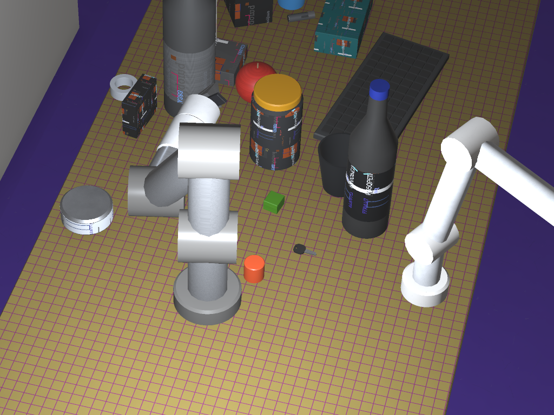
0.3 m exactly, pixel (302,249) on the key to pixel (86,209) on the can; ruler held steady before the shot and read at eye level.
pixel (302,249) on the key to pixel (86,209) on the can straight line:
0.3 m
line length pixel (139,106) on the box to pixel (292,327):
0.4 m
